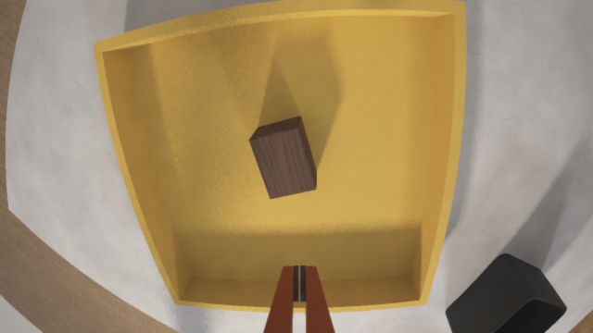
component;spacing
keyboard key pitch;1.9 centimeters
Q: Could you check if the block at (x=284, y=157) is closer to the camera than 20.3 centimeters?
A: yes
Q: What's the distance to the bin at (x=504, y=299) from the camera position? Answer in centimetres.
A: about 19.2 centimeters
